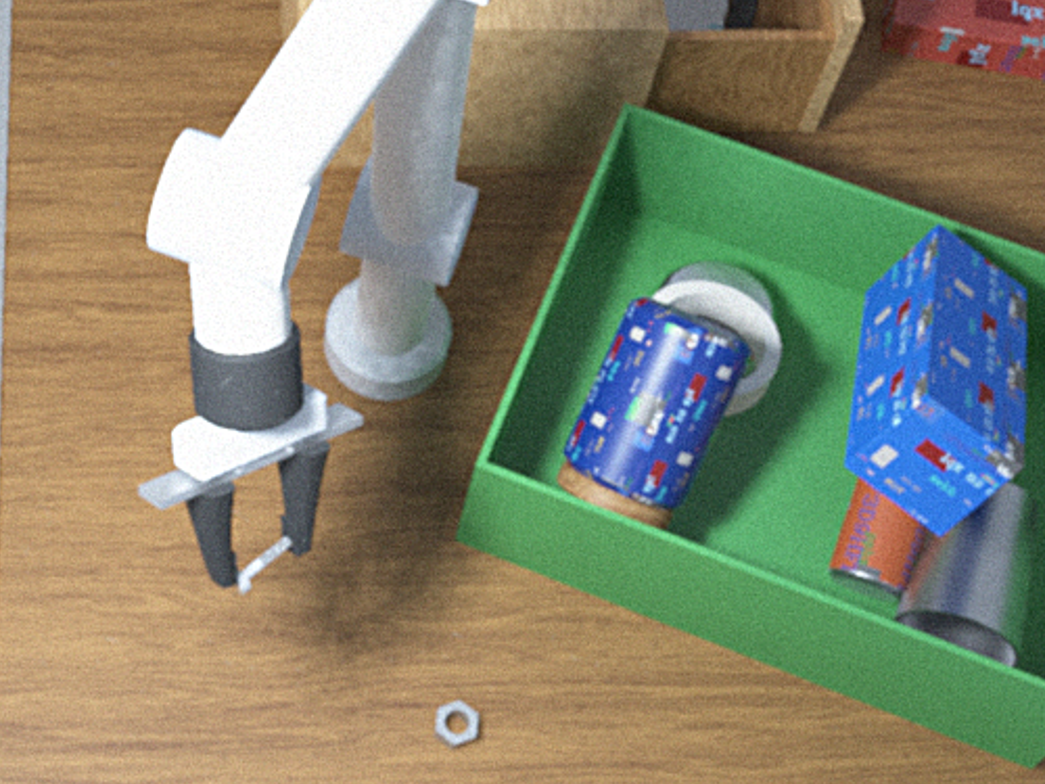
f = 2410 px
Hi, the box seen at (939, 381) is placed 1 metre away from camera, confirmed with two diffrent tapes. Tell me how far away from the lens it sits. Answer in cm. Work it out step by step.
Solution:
Distance = 100.0 cm (your figure)
So the depth is 100.0 cm.
